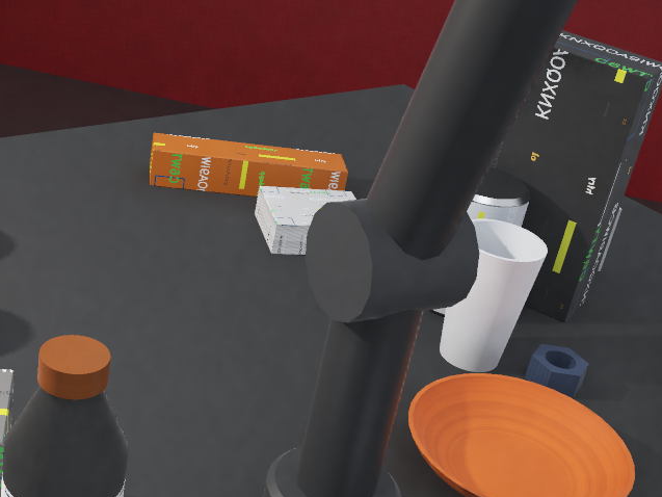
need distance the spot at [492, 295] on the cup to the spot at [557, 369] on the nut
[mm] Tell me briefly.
Around 79 mm, point to point.
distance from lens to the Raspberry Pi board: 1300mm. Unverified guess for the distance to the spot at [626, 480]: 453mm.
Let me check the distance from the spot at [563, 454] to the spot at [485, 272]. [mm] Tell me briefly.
137 mm or so.
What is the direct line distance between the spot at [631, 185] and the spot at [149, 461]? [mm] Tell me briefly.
It's about 3312 mm.
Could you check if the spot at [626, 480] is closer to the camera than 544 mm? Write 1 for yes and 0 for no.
0
